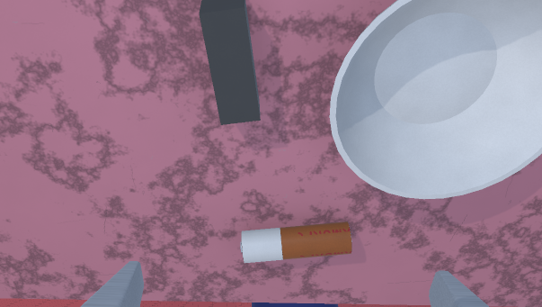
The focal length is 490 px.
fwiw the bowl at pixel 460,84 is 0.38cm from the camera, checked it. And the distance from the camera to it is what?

Roughly 26.8cm. The 0.38cm figure must have the wrong number or unit.

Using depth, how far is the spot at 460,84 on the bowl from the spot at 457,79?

0.3cm

